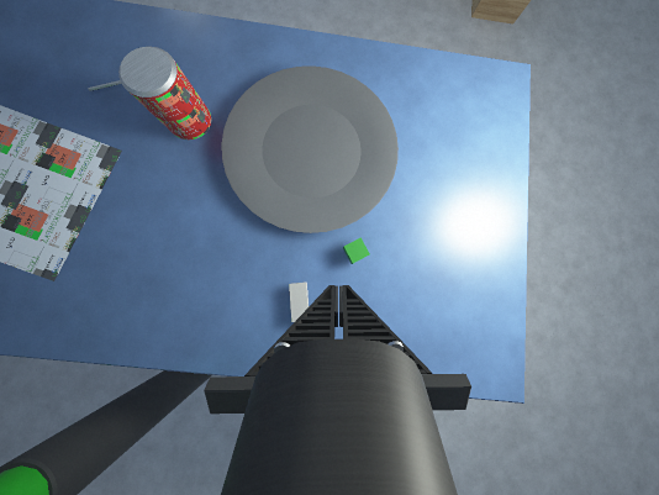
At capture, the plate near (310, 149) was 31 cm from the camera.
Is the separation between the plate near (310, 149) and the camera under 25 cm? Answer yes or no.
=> No
